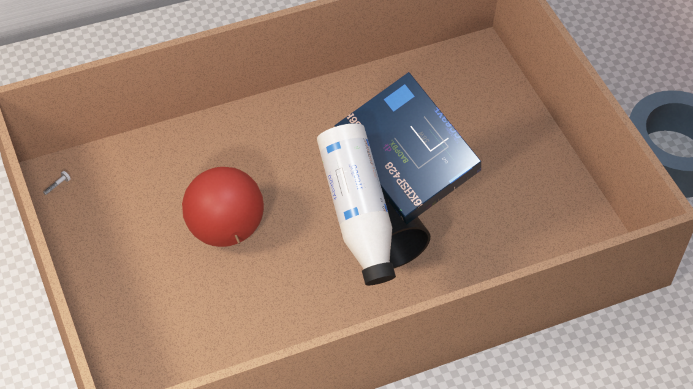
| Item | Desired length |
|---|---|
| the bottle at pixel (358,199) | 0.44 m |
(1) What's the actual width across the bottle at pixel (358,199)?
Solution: 0.05 m
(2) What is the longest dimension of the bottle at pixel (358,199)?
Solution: 0.16 m
